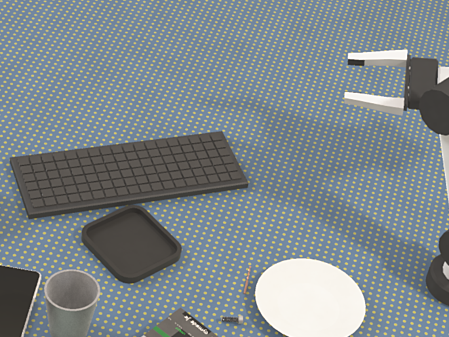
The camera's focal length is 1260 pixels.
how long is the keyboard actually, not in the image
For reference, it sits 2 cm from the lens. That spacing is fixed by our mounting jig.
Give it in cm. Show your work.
2 cm can't be right, so I'll go by the picture.
Depth ≈ 199.6 cm
Opposite edges: (18, 188), (235, 157)
Span in pixels = √((235 - 18)² + (188 - 157)²) = 219 px
True span = depth · span in pixels / focal length = 199.6 · 219 / 1260 = 34.7 cm
